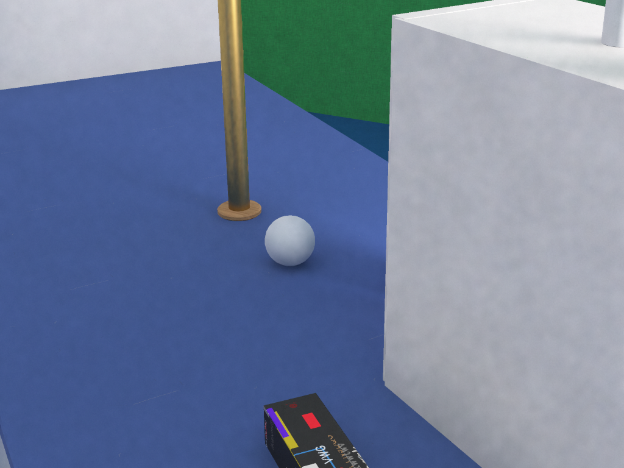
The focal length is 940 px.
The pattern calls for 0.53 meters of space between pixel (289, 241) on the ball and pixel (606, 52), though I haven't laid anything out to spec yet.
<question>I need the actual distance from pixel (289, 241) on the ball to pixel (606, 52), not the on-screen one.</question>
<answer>As the crow flies, pixel (289, 241) on the ball to pixel (606, 52) is 0.488 meters.</answer>
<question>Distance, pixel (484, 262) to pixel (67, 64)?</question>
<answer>The segment joining pixel (484, 262) and pixel (67, 64) has a length of 1.263 meters.</answer>
